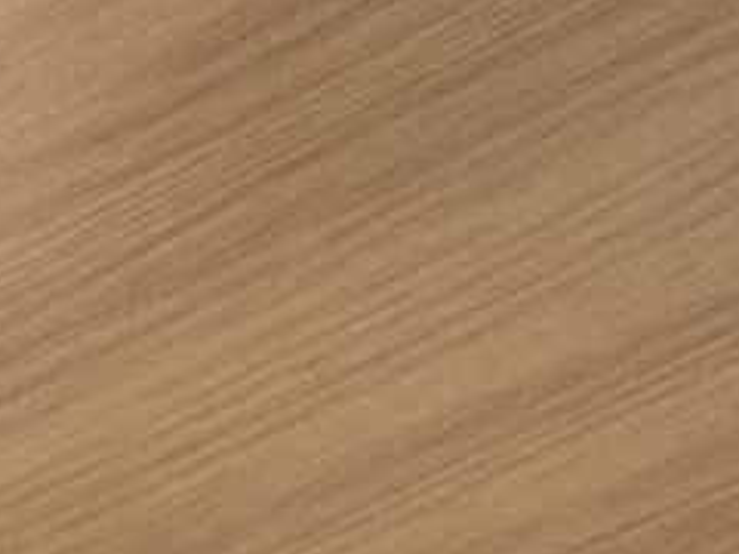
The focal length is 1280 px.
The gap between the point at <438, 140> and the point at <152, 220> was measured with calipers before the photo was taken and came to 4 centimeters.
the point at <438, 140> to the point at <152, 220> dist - 4 centimeters
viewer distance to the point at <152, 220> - 17 centimeters
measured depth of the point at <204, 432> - 19 centimeters
